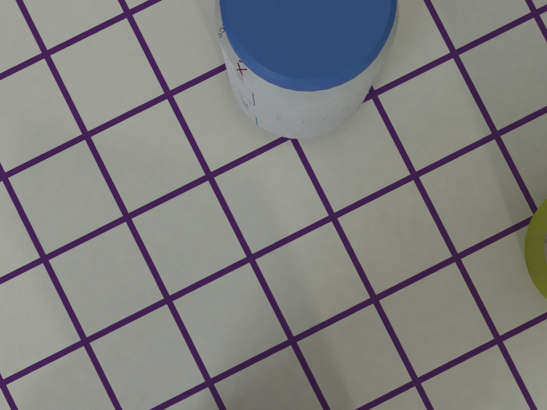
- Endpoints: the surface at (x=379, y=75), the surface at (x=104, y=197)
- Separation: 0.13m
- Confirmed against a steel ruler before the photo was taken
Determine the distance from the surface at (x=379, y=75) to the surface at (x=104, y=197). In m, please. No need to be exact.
0.13m.

